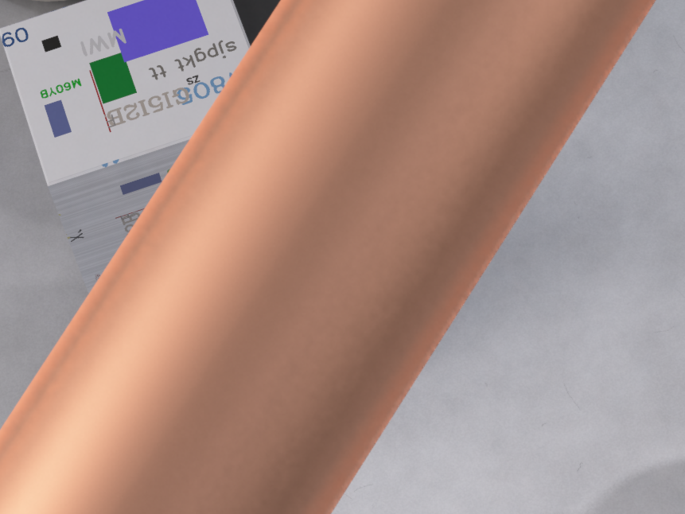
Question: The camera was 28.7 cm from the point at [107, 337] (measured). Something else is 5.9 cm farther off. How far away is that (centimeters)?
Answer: That comes to 34.6 cm.

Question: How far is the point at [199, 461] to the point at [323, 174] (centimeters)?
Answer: It comes to 3.4 cm.

